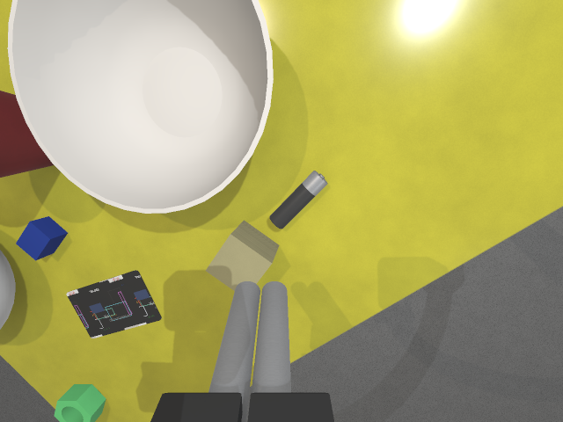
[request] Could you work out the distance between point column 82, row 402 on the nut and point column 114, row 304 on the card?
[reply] 11.3 cm
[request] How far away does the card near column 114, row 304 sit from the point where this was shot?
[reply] 26.4 cm
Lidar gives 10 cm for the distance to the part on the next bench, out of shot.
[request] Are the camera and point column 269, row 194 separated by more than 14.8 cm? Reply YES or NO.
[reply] YES
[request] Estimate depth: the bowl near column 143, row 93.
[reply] 20.8 cm
